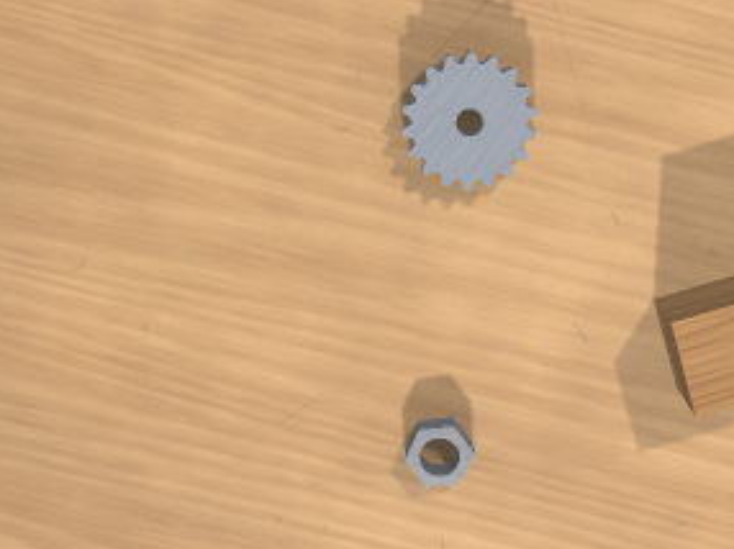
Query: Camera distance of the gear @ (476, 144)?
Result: 386 mm
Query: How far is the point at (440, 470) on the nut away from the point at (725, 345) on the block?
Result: 99 mm
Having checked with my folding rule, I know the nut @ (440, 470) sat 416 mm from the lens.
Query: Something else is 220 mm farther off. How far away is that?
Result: 636 mm
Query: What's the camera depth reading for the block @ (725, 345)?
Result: 378 mm
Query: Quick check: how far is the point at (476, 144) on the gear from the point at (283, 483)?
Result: 128 mm
